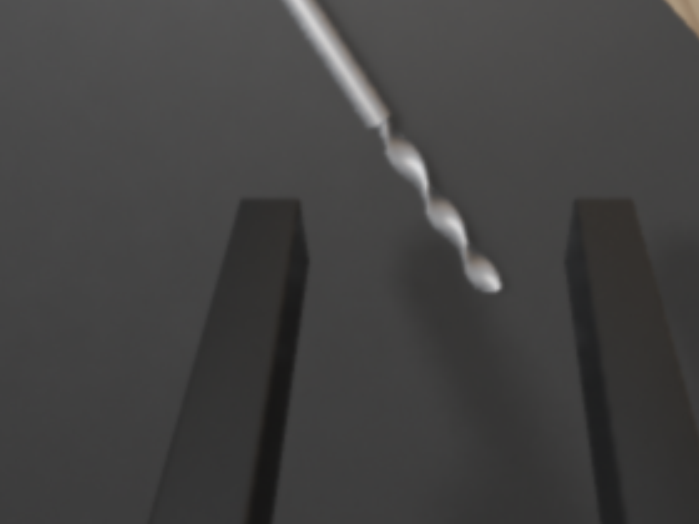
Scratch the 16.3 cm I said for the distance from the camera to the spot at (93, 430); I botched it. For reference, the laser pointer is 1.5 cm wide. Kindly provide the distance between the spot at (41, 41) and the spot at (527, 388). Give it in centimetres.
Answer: I'd say 12.2 cm.
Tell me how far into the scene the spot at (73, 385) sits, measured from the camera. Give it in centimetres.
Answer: Roughly 20.4 cm.
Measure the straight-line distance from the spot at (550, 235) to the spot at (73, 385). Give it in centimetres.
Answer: ~10.9 cm
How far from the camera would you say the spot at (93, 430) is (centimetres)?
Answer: It's roughly 20.9 cm from the lens.
